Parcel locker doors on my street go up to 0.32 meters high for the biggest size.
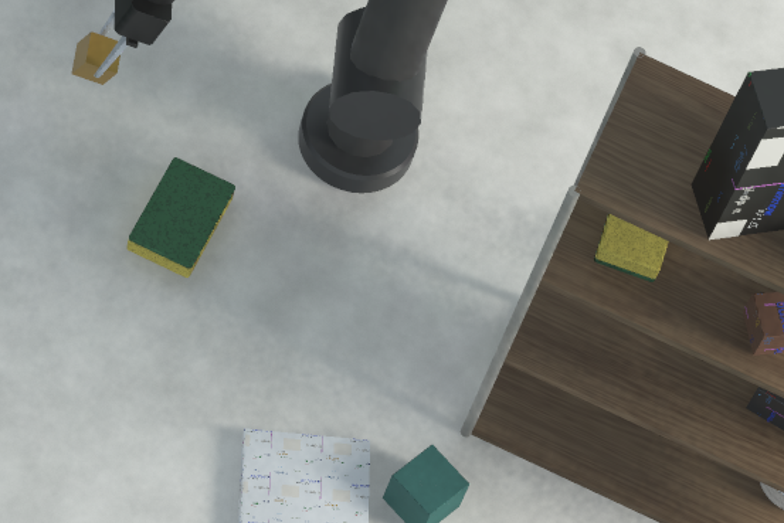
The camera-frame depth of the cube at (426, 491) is 3.5 meters.
